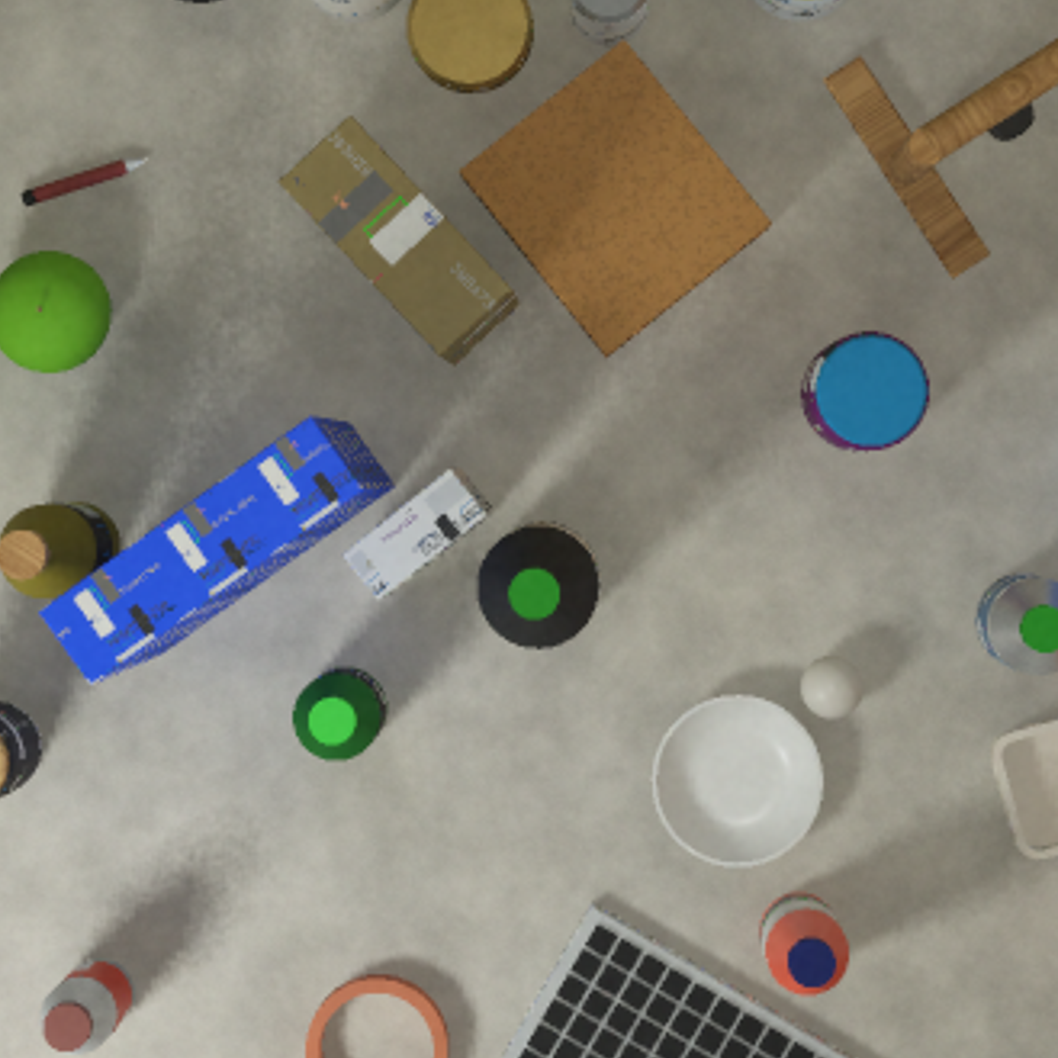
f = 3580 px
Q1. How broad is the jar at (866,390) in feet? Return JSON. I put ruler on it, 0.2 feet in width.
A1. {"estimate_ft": 0.2}

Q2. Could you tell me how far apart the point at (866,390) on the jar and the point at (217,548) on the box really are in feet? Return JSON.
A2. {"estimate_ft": 1.1}

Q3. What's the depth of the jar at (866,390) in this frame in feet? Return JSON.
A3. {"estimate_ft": 5.7}

